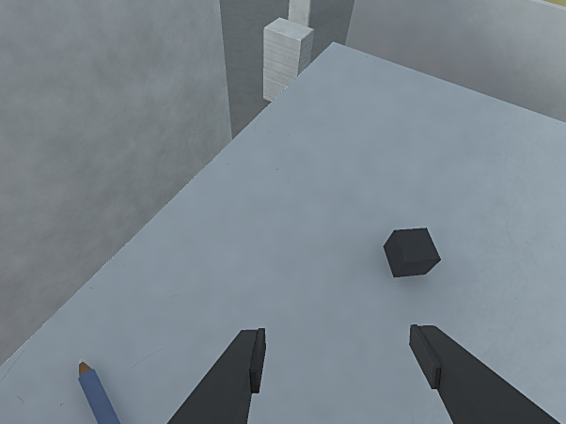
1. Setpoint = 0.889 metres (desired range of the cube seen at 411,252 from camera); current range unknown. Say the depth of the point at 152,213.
About 0.768 metres from the camera.
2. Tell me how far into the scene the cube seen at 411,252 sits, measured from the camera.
Depth: 0.27 metres.
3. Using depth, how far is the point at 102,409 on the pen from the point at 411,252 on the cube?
That's roughly 0.258 metres.
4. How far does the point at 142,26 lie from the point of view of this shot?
Roughly 0.508 metres from the viewpoint.
